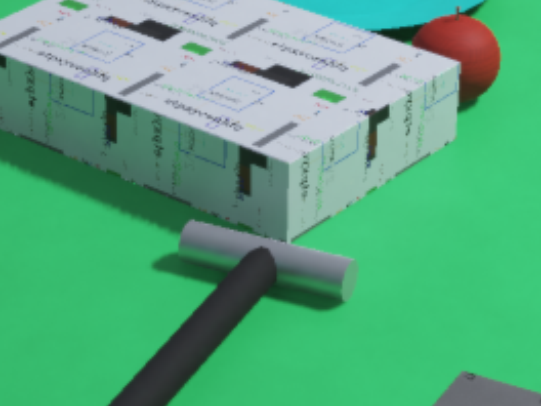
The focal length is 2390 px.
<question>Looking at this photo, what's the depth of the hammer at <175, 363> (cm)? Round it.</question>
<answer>Somewhere near 135 cm.</answer>
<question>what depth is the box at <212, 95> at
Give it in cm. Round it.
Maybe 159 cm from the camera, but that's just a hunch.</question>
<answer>It's about 157 cm away.</answer>
